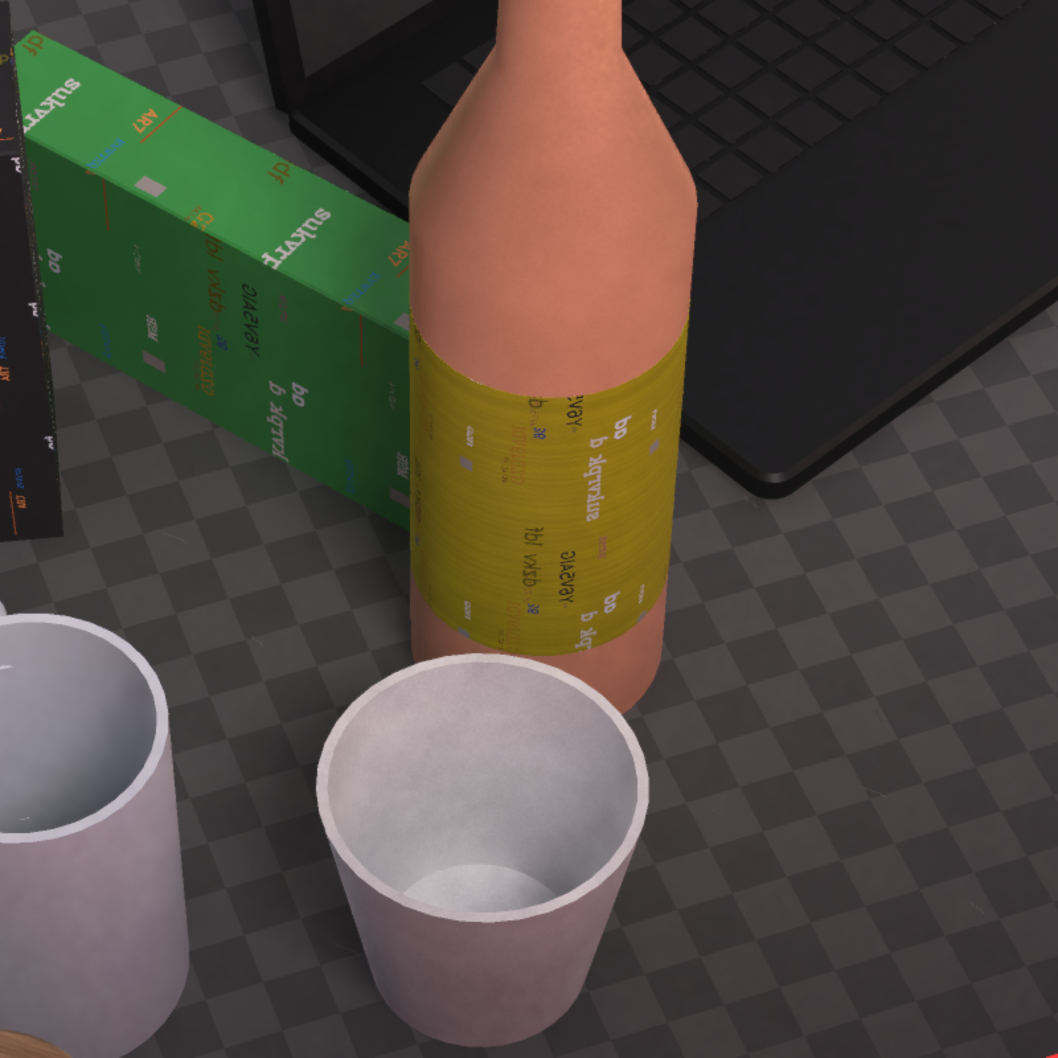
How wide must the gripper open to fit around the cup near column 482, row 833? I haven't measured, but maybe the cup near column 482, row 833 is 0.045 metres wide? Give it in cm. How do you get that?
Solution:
Distance from the camera ≈ 96.0 cm
Opposite edges: (345, 892), (648, 793)
Size in pixels = sqrt((648 - 345)^2 + (892 - 793)^2) = 319 px
Focal length ≈ 3630 px
Real size = distance from the camera * size in pixels / focal length = 96.0 * 319 / 3630 = 8.4 cm
